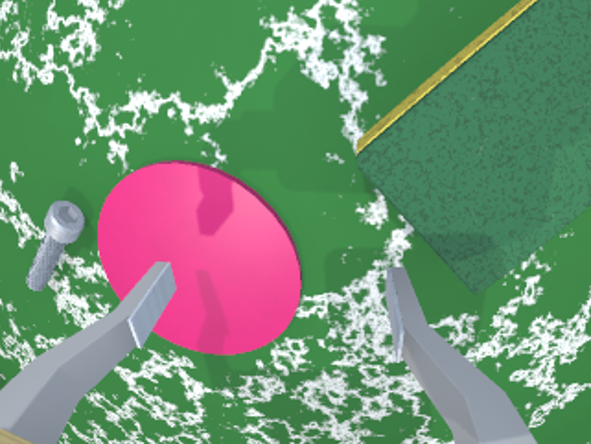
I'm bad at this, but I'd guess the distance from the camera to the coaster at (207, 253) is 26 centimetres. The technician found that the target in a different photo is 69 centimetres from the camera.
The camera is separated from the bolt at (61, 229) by 15 centimetres.
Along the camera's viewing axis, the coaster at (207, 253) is 16 centimetres out.
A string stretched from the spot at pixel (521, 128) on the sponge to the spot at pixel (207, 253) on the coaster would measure 13 centimetres.
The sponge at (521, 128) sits 10 centimetres from the camera.
